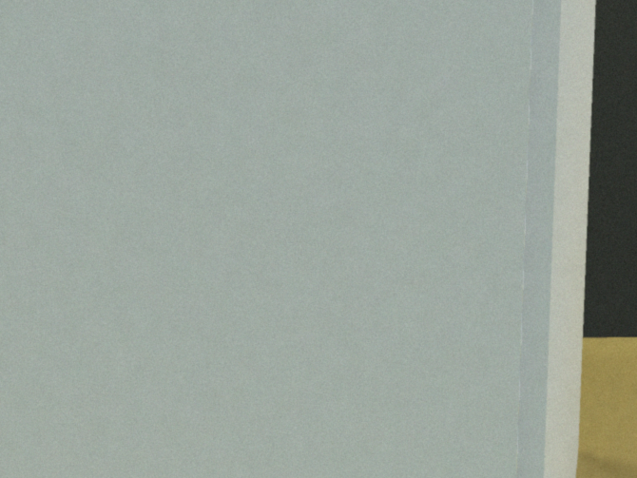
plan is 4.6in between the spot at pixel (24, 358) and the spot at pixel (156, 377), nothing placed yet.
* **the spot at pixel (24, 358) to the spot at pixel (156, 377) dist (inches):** 0.9
